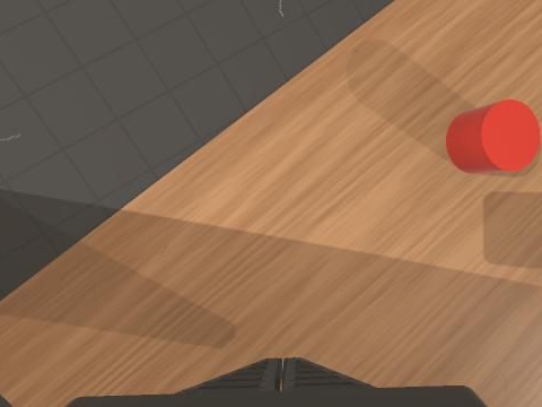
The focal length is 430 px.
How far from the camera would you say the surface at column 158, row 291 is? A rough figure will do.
It's roughly 16 cm from the lens.

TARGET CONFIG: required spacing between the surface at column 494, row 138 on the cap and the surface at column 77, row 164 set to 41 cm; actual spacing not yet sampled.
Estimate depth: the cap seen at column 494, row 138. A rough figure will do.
16 cm, roughly.

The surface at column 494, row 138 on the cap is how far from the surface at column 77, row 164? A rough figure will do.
It's about 15 cm.

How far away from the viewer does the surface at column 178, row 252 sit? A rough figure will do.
The surface at column 178, row 252 sits about 16 cm away.

